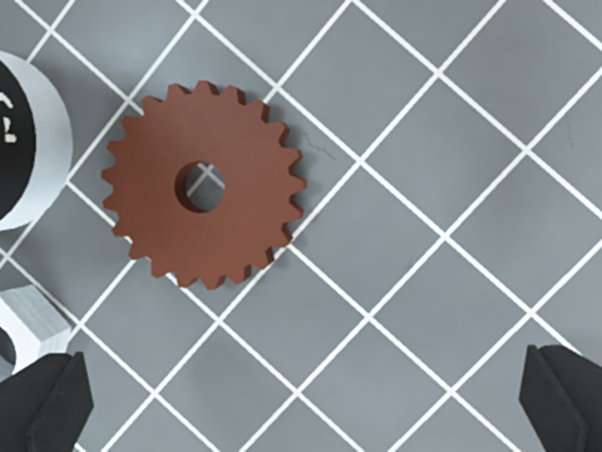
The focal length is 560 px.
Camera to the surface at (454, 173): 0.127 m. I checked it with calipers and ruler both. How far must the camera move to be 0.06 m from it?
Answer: 0.067 m
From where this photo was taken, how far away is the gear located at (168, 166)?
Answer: 0.128 m
